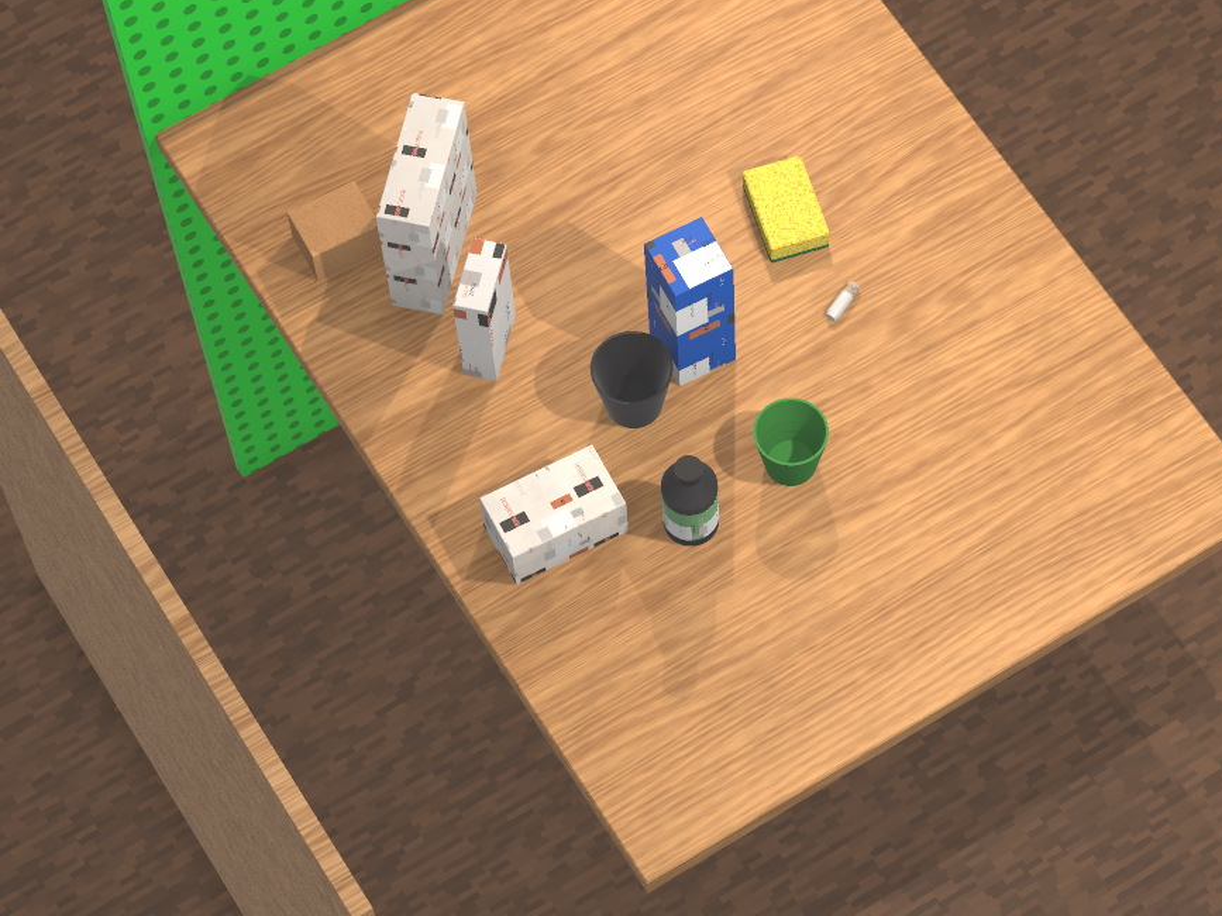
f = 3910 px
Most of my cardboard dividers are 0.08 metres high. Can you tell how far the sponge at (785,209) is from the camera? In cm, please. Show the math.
Actual span ≈ 10.9 cm
Edge pixels: (769, 164), (802, 253)
Span in the image = √((802 - 769)² + (253 - 164)²) = 95 px
Distance from the camera = focal length · actual span / span in the image = 3910 · 10.9 / 95 = 448.6 cm
